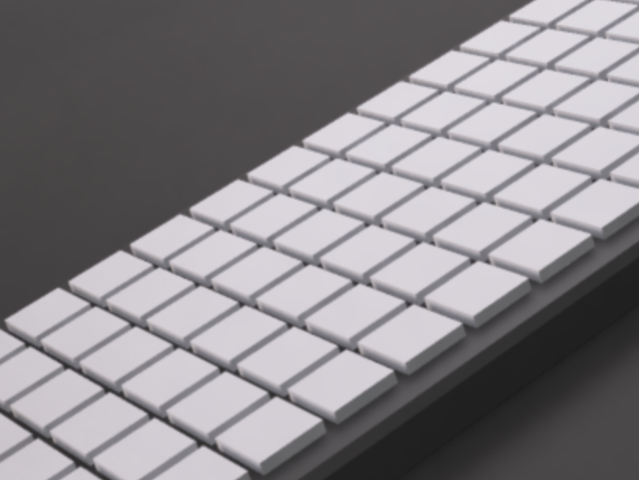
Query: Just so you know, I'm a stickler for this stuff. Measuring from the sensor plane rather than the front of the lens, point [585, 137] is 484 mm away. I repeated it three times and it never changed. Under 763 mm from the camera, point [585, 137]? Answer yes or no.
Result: Yes.
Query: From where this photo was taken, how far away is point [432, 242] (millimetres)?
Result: 465 mm.
